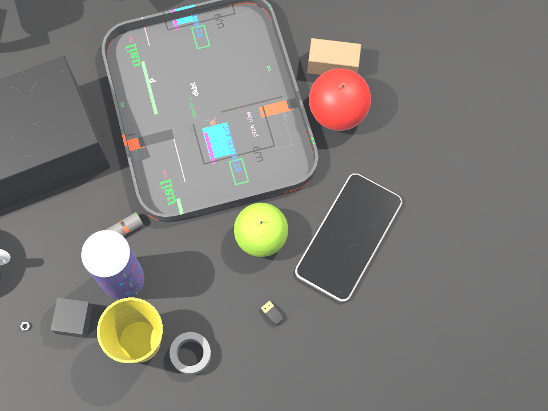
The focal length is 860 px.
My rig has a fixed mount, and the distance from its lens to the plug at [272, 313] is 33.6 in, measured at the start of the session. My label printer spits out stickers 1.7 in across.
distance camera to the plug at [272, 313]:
33.6 in.
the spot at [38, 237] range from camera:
34.7 in.
